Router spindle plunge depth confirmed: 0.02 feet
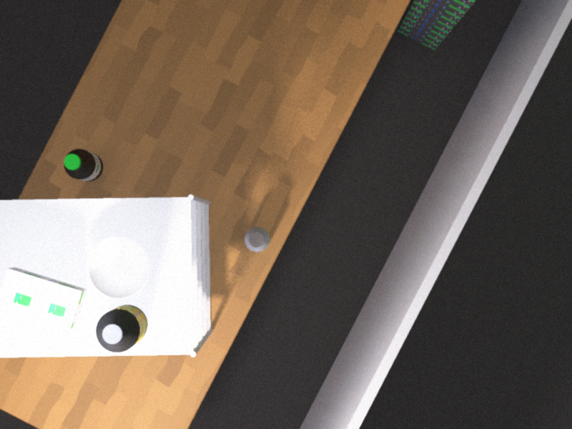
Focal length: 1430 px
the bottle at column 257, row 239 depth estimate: 9.2 feet.
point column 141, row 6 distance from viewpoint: 9.7 feet.
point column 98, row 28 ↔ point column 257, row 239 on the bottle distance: 3.9 feet.
